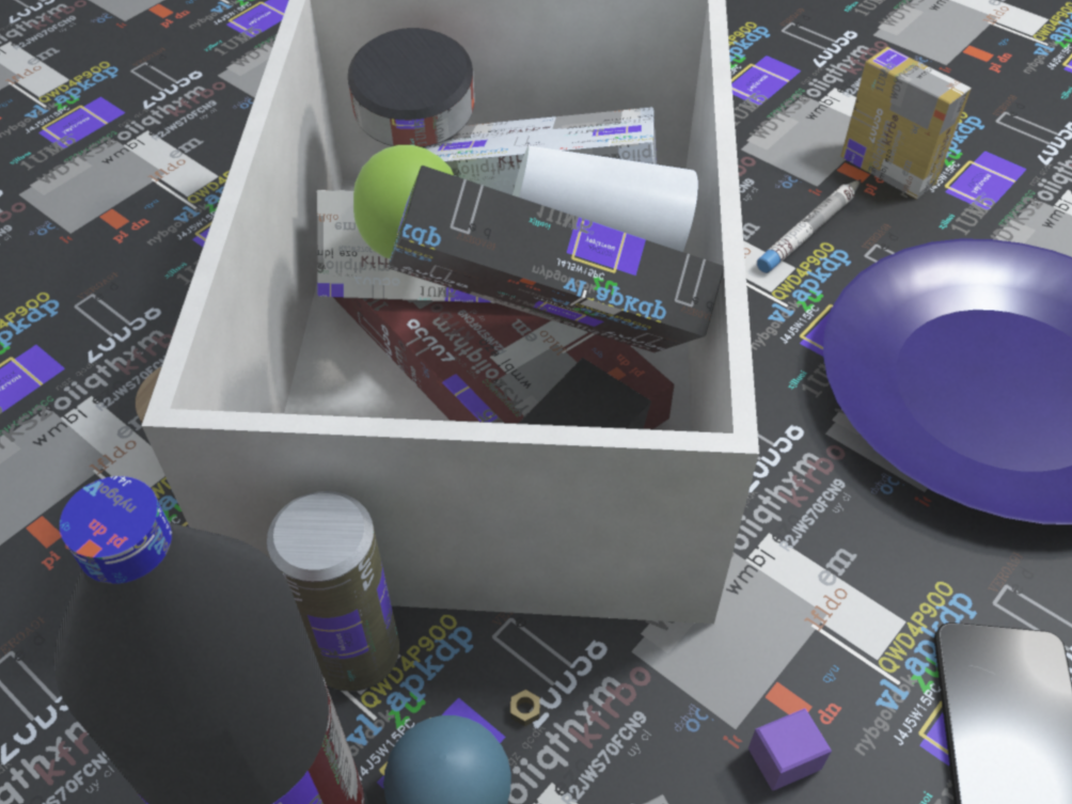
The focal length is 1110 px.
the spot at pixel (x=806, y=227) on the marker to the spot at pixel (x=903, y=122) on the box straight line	4.3 in.
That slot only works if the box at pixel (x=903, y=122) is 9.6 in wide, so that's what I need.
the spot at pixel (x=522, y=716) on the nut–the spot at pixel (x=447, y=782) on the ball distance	3.4 in.
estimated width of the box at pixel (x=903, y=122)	3.1 in.
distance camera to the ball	21.3 in.
